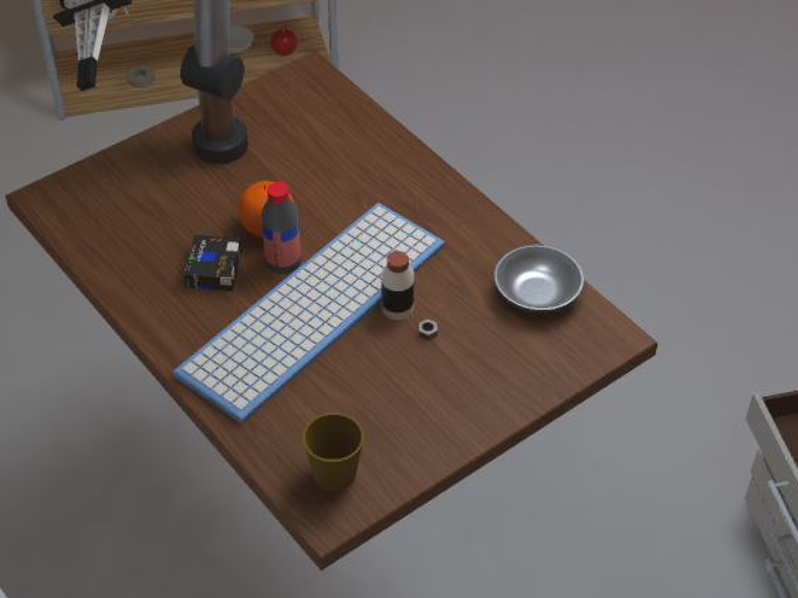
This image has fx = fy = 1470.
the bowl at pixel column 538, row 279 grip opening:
0.12 m.
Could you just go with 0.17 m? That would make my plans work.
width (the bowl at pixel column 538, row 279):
0.12 m.
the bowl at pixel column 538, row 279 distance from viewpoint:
2.13 m.
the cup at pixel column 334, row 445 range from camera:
1.91 m.
